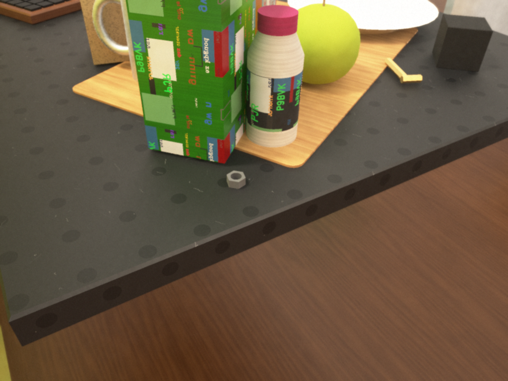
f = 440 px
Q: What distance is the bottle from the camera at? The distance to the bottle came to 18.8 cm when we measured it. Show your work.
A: Distance from the camera ≈ 18.8 cm (from the question)
There's nothing to calculate: the depth is 18.8 cm.
